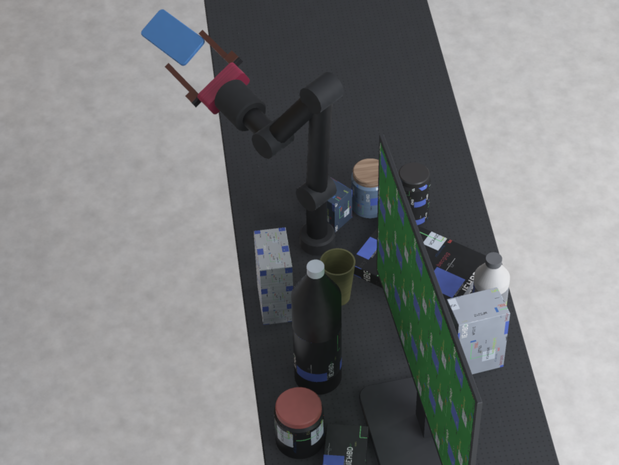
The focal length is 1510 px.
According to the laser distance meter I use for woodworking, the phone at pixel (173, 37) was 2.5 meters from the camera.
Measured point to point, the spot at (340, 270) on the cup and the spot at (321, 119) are 0.28 meters apart.
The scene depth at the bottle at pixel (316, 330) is 2.21 meters.
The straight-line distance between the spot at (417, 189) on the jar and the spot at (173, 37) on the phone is 0.48 meters.
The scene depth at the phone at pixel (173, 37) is 2.5 meters.
